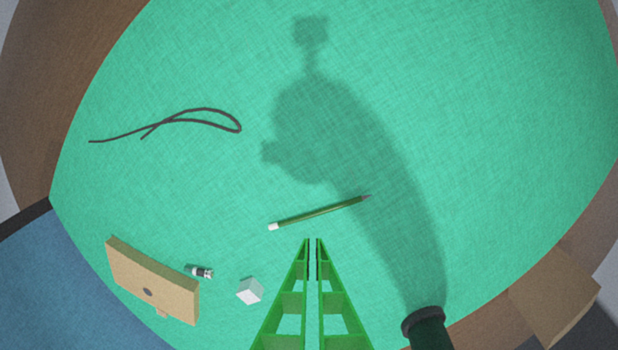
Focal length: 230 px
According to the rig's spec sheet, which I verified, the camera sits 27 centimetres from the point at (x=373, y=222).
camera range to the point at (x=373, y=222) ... 27 centimetres.
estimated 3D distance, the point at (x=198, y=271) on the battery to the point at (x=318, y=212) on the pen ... 21 centimetres.
